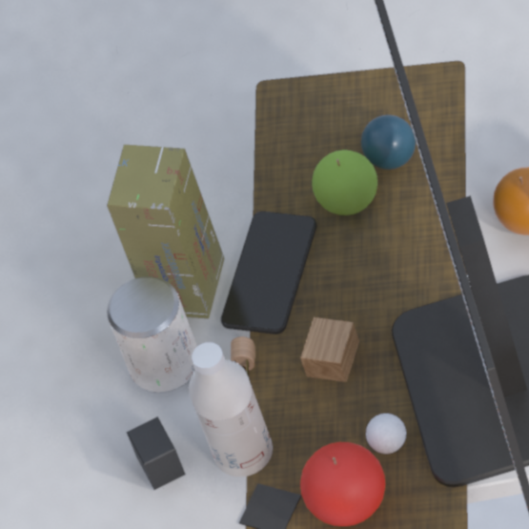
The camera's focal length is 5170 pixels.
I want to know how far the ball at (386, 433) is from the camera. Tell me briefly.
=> In camera coordinates, the ball at (386, 433) has a depth of 5.15 m.
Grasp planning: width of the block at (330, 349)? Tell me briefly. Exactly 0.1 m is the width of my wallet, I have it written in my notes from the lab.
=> The block at (330, 349) has a width of 0.05 m.
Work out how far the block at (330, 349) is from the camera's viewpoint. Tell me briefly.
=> The distance between the lens and the block at (330, 349) is 5.22 m.
